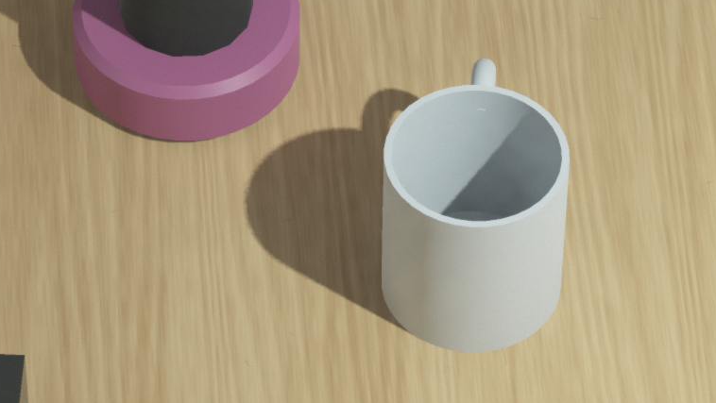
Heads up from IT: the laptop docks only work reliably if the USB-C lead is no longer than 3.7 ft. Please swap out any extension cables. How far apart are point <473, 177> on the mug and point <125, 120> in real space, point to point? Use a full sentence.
Going straight from point <473, 177> on the mug to point <125, 120> covers 0.5 ft.
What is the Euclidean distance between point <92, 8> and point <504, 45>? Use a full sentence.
A string stretched from point <92, 8> to point <504, 45> would measure 0.6 ft.
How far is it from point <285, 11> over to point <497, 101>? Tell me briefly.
Between point <285, 11> and point <497, 101>, the distance is 0.4 ft.
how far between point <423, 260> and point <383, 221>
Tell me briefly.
The straight-line distance between point <423, 260> and point <383, 221> is 0.1 ft.
